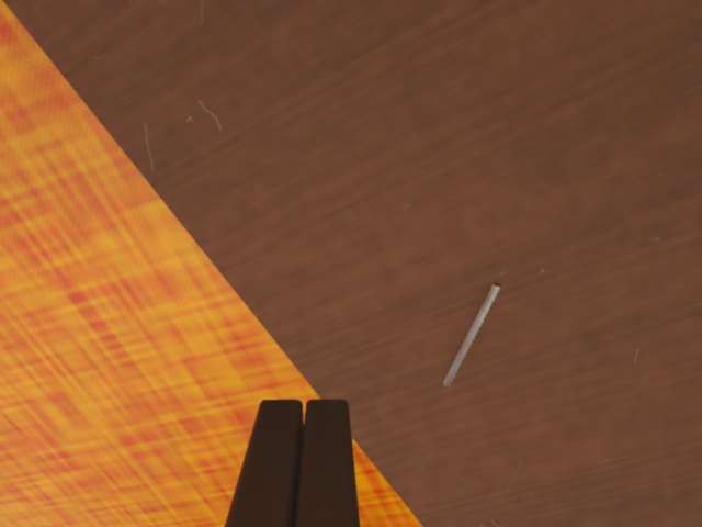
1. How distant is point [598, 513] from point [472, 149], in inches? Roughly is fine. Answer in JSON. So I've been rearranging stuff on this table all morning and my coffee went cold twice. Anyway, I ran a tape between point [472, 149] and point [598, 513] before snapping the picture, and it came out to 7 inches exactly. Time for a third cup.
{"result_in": 7}
